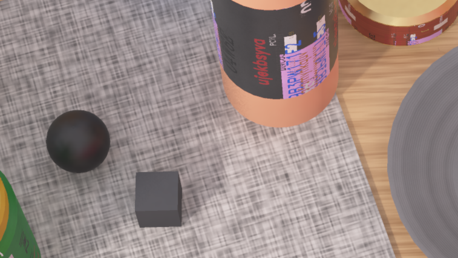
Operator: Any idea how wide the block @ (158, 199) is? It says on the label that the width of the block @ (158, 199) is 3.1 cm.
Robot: 3.1 cm
